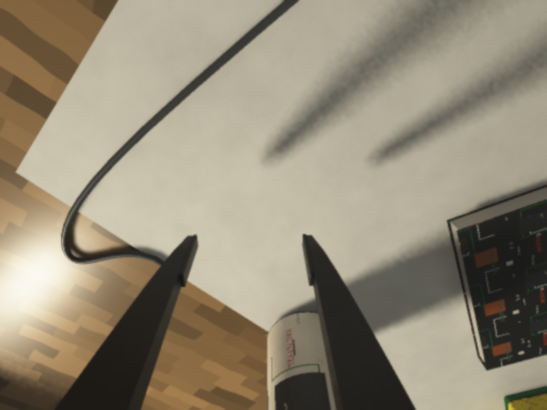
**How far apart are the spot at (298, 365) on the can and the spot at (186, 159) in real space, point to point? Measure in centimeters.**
~16.4cm

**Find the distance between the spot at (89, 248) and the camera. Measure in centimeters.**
~24.3cm

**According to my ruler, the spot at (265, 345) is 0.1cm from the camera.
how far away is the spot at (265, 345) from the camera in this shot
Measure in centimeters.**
About 29.7cm, going by the photo. Is 0.1cm a typo?

